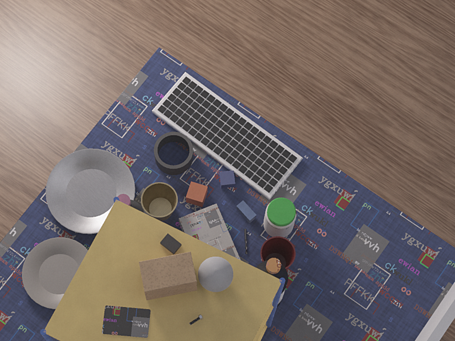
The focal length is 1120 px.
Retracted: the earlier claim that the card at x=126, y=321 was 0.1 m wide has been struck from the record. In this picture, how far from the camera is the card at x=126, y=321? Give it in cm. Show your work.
Real size ≈ 5.2 cm
Edges: (125, 335), (127, 307)
Apparent size = √((127 - 125)² + (335 - 307)²) = 28 px
Distance = focal length · real size / apparent size = 1120 · 5.2 / 28 = 208.0 cm
